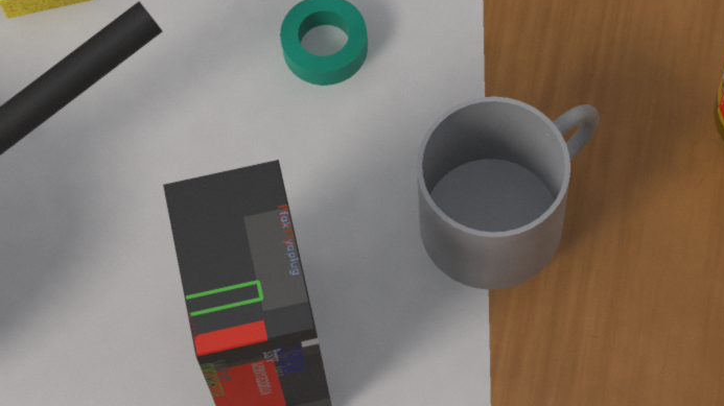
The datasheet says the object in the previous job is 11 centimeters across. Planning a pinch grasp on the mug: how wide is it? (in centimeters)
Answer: 8.9 centimeters
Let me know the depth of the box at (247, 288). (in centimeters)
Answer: 95.9 centimeters
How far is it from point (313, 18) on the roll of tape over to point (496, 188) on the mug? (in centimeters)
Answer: 16.2 centimeters
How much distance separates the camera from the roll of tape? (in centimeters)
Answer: 118.3 centimeters
